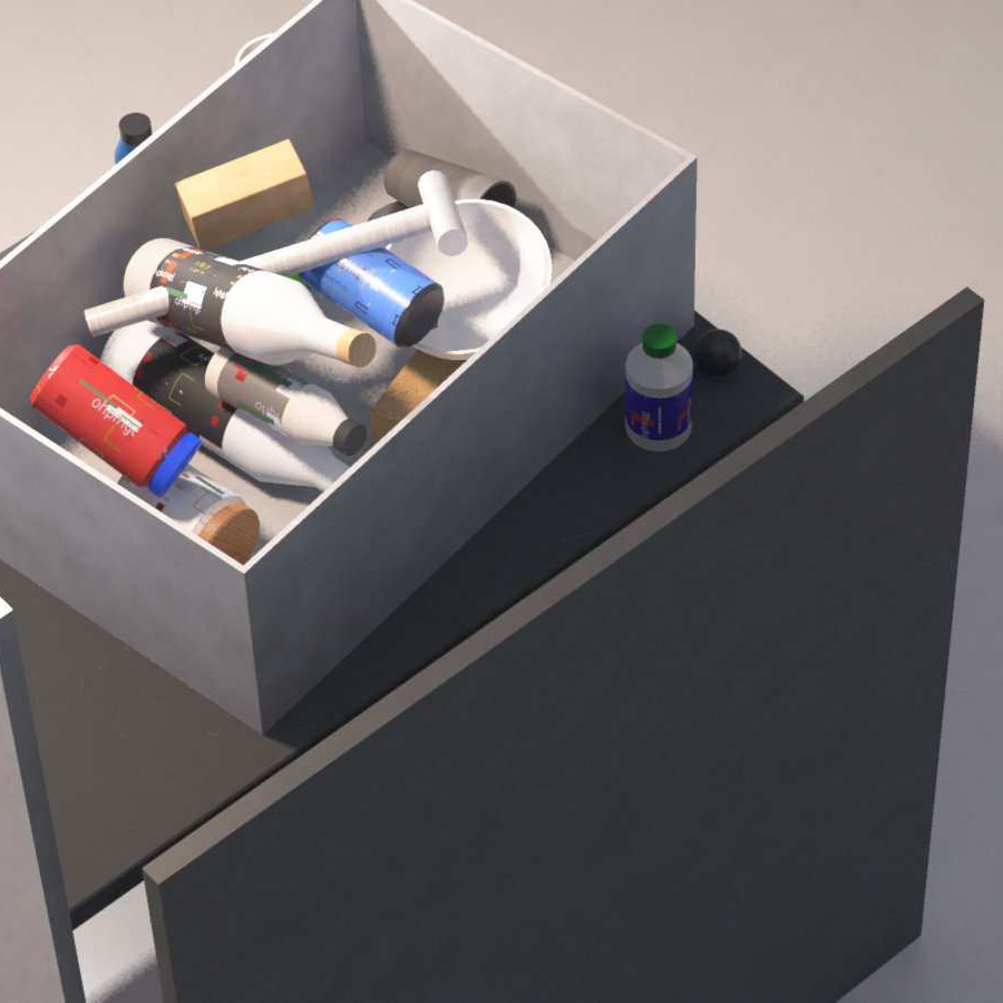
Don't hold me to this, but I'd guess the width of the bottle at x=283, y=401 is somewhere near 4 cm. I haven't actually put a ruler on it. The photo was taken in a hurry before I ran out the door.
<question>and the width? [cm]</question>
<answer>5 cm</answer>
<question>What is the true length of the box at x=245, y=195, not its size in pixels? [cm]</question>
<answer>11 cm</answer>
